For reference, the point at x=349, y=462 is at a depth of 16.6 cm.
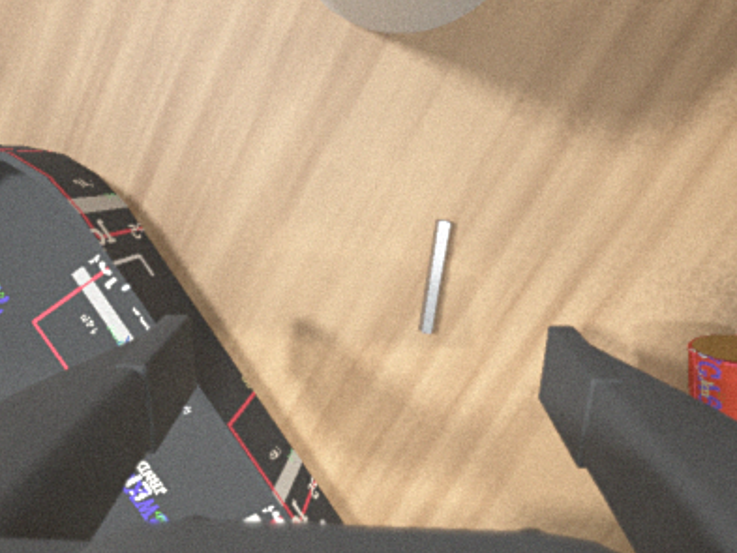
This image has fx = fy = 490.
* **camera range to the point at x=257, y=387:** 16.4 cm.
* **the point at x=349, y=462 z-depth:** 16.6 cm.
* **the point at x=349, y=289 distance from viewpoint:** 15.3 cm.
